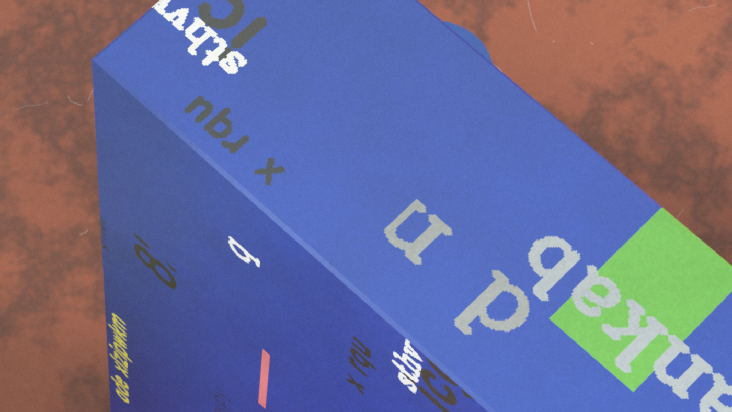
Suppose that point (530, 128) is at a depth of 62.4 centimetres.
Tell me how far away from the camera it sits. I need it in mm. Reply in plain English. According to the information above, 624 mm.
